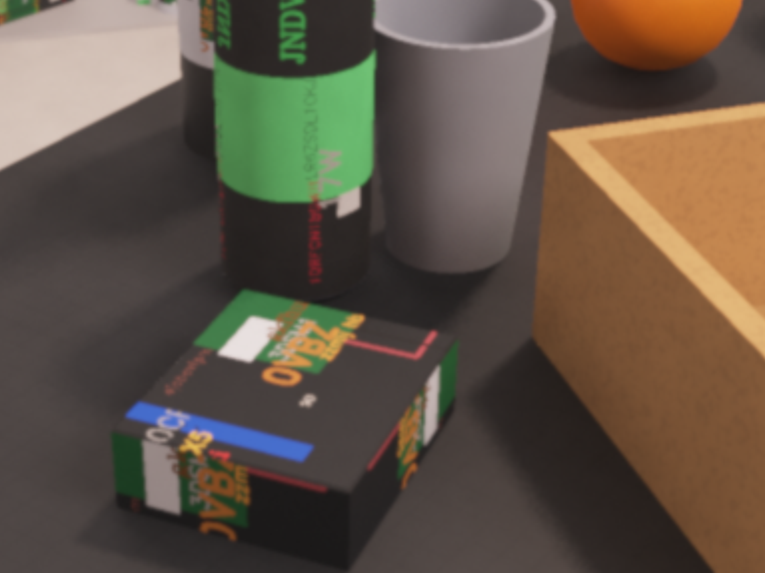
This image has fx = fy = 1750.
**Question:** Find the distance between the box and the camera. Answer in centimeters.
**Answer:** 49.5 centimeters

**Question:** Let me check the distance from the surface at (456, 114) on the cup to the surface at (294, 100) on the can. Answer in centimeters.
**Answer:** 5.9 centimeters

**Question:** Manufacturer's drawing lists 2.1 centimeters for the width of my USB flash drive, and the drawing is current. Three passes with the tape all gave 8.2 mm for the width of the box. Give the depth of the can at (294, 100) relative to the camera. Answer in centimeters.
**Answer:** 56 centimeters

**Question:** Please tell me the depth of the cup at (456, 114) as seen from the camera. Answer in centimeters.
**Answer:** 58.5 centimeters

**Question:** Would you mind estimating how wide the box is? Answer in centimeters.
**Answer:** It looks closer to 8.2 centimeters, so I'd double-check that 8.2 mm.

